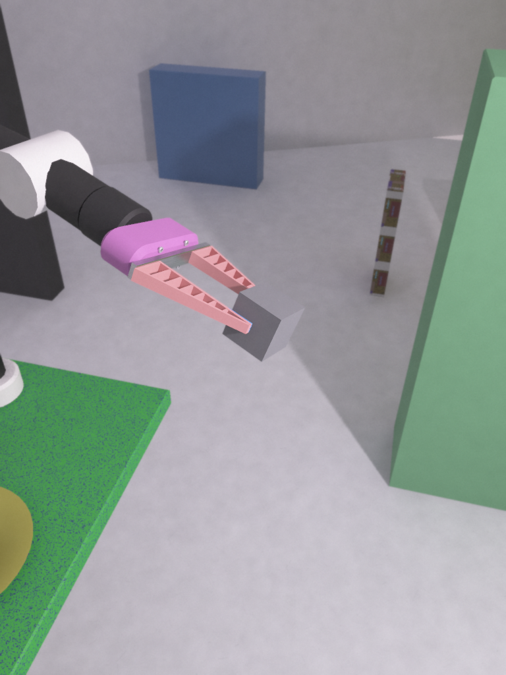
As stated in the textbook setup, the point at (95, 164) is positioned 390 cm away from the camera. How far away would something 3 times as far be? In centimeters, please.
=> 1170
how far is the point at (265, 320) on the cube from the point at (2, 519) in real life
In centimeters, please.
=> 42
